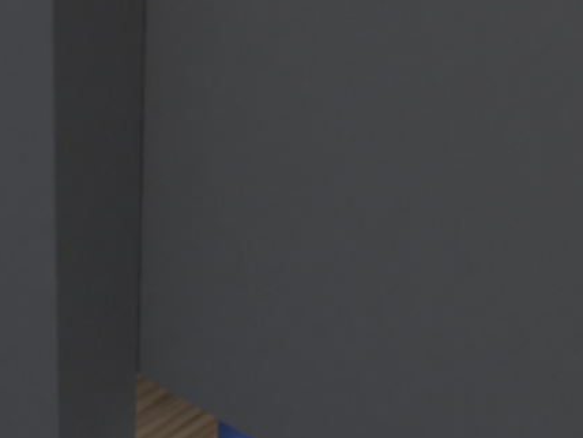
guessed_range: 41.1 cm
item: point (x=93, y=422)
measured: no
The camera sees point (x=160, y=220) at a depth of 39 cm.
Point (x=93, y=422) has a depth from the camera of 40.9 cm.
